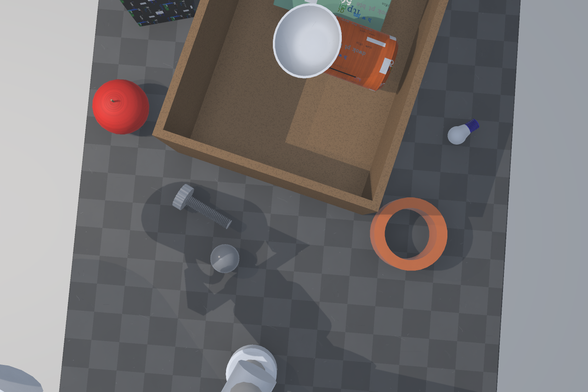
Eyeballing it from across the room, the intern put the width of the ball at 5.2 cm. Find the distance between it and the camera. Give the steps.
Real size ~ 4.1 cm
Edges: (214, 248), (234, 268)
Size in pixels = sqrt((234 - 214)**2 + (268 - 248)**2) = 28 px
Focal length ~ 590 px
Depth = focal length * real size / size in pixels = 590 * 4.1 / 28 = 86.4 cm
